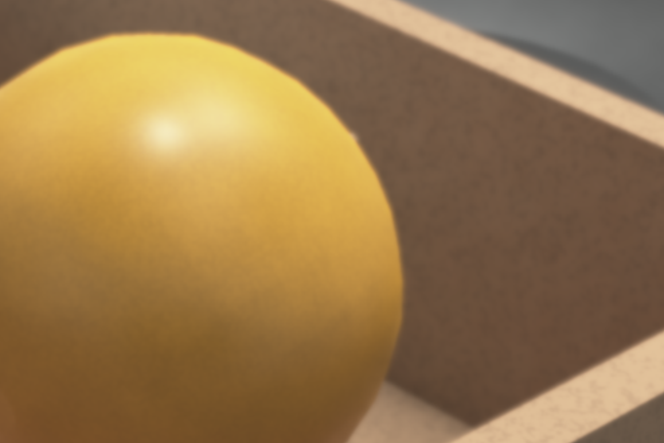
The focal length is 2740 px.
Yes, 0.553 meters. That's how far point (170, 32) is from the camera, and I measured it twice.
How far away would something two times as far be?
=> Going by the figure you gave, it's 1.106 meters.
